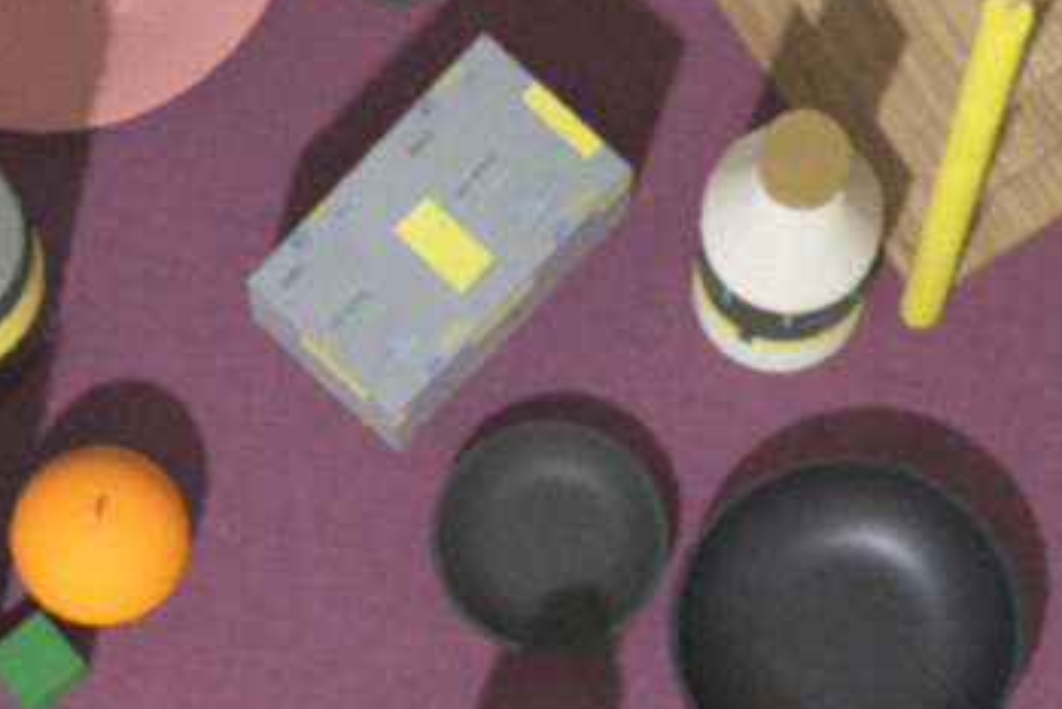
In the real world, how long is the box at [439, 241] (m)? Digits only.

0.13

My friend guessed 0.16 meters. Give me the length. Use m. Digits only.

0.13

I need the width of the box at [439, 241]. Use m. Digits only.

0.08

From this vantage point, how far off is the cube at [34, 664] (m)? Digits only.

2.7

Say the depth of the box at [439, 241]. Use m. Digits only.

2.67

